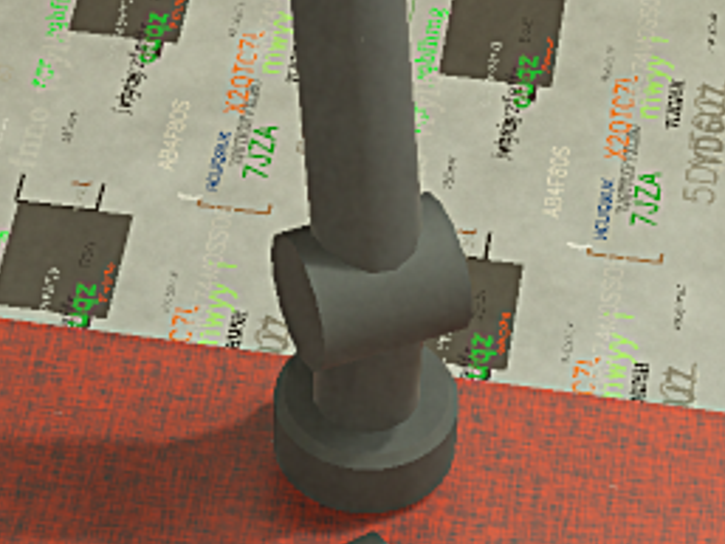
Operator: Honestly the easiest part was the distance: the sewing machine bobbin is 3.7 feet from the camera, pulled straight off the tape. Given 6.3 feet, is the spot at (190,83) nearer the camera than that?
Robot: No.
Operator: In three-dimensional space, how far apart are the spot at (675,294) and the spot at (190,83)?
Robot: 1.4 feet.
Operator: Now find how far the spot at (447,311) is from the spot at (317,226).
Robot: 0.2 feet.
